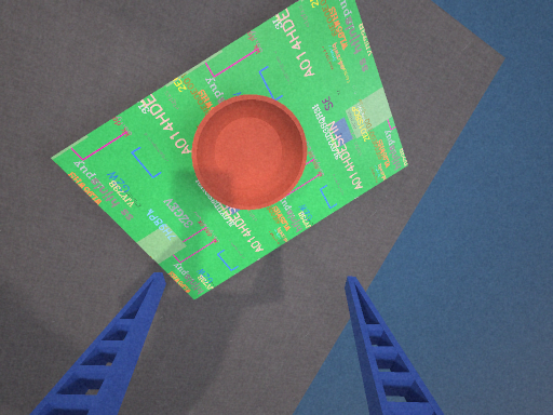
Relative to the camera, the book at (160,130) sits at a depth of 7 inches.
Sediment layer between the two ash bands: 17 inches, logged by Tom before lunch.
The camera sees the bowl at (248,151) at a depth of 8 inches.
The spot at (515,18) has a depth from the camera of 46 inches.
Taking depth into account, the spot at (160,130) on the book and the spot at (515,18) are 63 inches apart.
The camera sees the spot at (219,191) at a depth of 8 inches.
